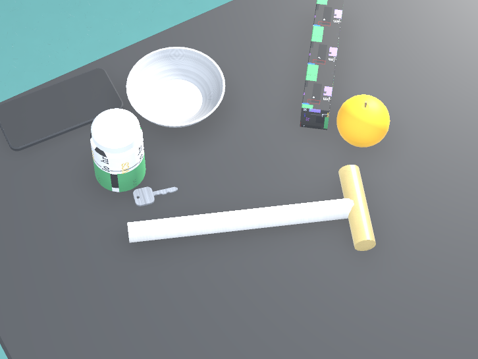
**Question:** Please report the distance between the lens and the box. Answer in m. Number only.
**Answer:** 1.75

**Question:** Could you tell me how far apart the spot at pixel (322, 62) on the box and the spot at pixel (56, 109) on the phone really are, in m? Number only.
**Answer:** 0.35

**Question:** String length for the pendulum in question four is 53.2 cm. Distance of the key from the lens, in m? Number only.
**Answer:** 1.68

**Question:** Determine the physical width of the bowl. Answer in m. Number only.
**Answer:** 0.13

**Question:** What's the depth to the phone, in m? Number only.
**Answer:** 1.75

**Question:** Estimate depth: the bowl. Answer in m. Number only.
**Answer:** 1.78

